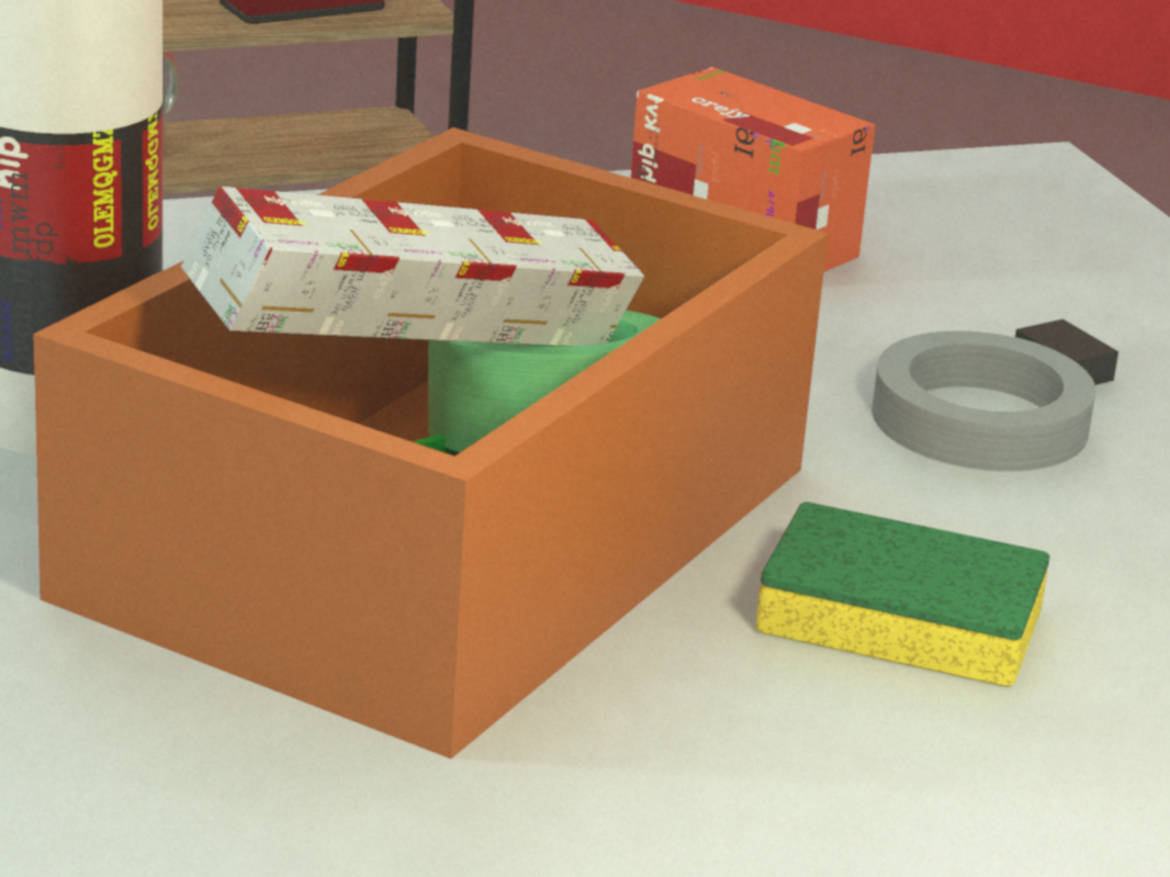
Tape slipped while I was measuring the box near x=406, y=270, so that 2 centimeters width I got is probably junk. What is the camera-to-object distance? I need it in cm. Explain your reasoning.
Actual size ≈ 5.6 cm
Opposite edges: (406, 338), (418, 205)
Size in the image = √((418 − 406)² + (338 − 205)²) = 134 px
Focal length ≈ 2780 px
Distance = focal length × actual size / size in the image = 2780 × 5.6 / 134 = 116.2 cm
